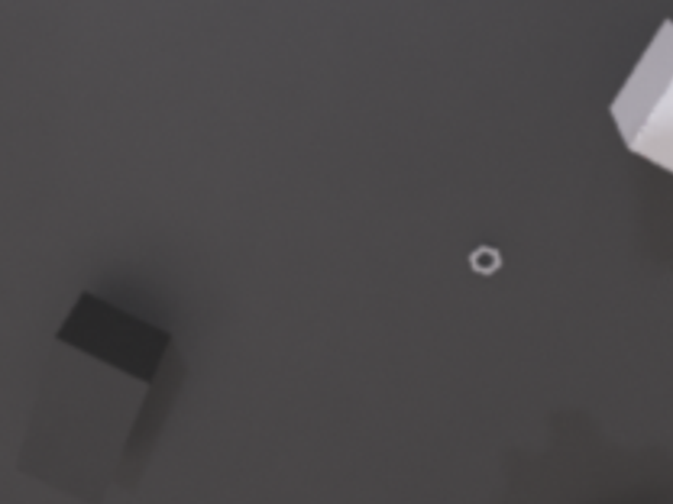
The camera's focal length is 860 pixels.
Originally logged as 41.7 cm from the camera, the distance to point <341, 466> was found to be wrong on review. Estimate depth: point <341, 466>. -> 35.3 cm
